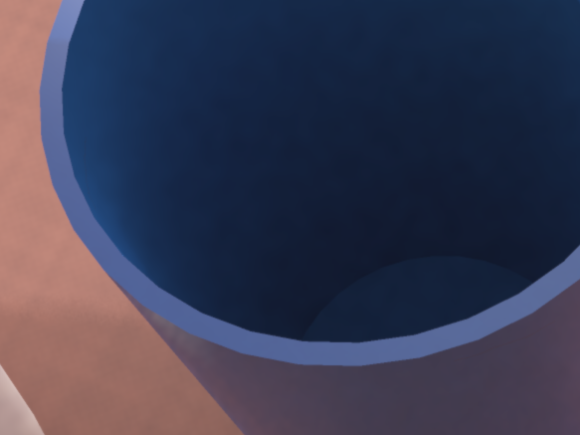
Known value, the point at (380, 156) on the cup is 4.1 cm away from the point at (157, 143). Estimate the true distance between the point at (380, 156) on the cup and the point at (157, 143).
4.1 cm
